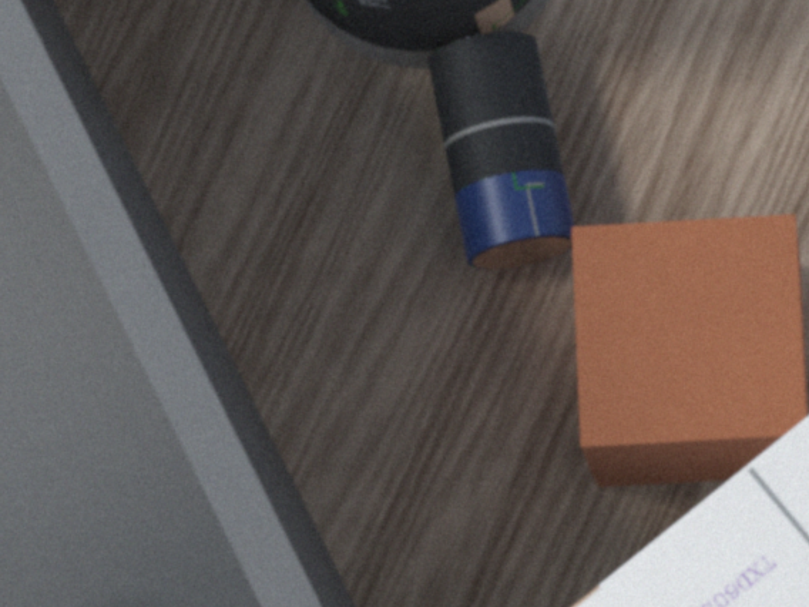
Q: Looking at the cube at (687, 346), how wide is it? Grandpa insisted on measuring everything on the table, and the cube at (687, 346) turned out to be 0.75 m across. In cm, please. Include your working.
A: 0.75 m can't be right, so I'll go by the picture.
Distance ≈ 89.1 cm
Opposite edges: (577, 357), (803, 344)
Apparent size = sqrt((803 - 577)^2 + (357 - 344)^2) = 226 px
Focal length ≈ 4040 px
Actual size = distance * apparent size / focal length = 89.1 * 226 / 4040 = 5.0 cm
